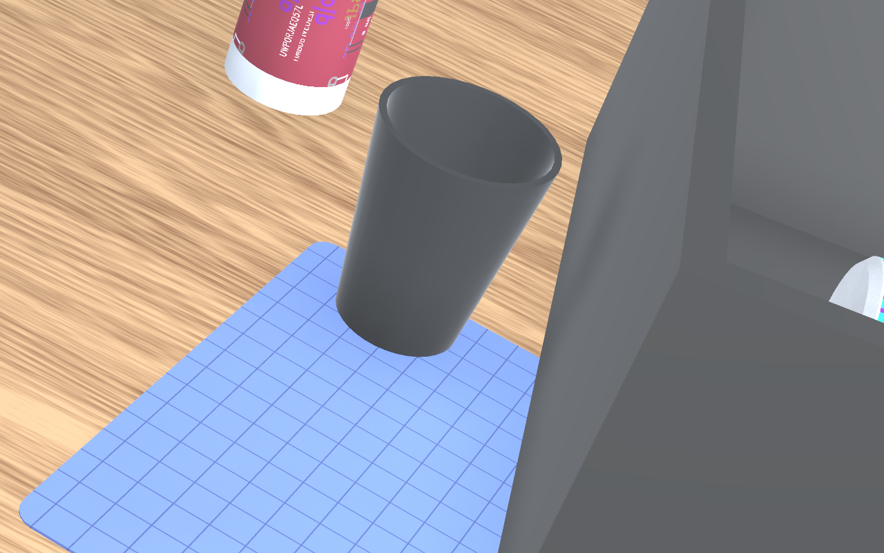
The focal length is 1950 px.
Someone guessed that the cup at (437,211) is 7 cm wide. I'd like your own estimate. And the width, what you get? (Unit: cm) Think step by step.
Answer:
Distance ≈ 71.5 cm
Endpoints: (357, 201), (518, 237)
Span in the image = √((518 − 357)² + (237 − 201)²) = 165 px
Actual span = distance × span in the image ÷ focal length = 71.5 × 165 ÷ 1950 = 6.0 cm
